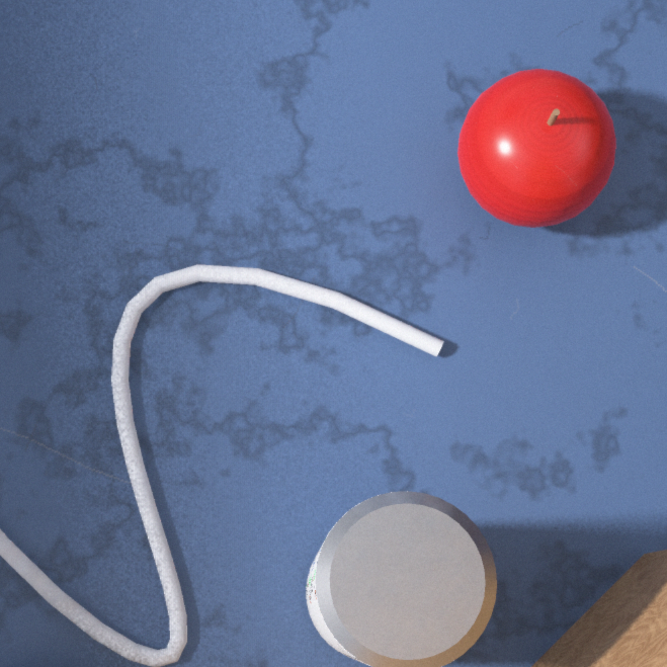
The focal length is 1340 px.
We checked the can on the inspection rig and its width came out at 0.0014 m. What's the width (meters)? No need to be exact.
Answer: It looks closer to 0.05 m, so I'd double-check that 0.0014 m.
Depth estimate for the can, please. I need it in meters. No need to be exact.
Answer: 0.39 m.
